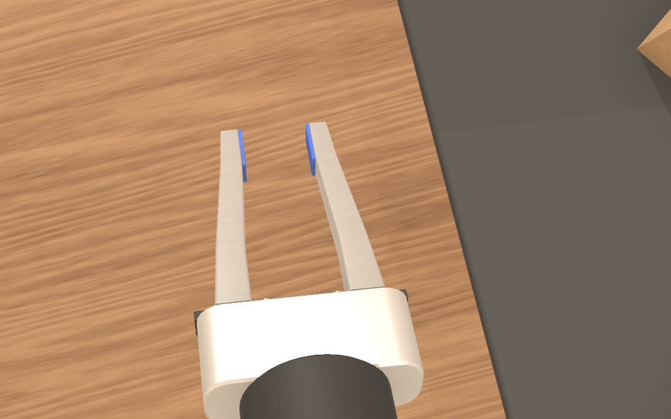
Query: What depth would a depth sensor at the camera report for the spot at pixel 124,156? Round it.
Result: 152 cm
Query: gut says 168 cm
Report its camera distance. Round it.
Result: 152 cm
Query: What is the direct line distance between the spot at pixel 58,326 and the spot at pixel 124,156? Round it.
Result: 23 cm
